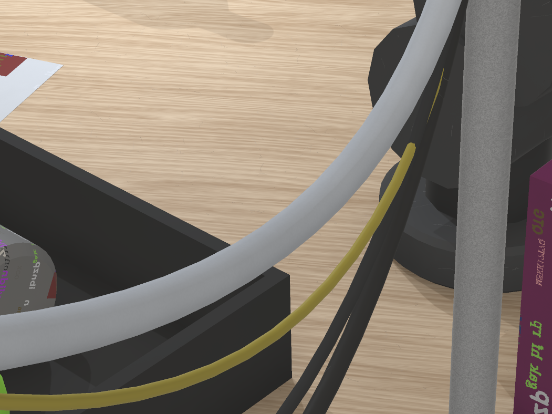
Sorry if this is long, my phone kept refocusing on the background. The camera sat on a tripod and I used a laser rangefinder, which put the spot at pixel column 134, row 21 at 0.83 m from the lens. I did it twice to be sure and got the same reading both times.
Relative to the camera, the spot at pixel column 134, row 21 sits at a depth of 0.83 m.
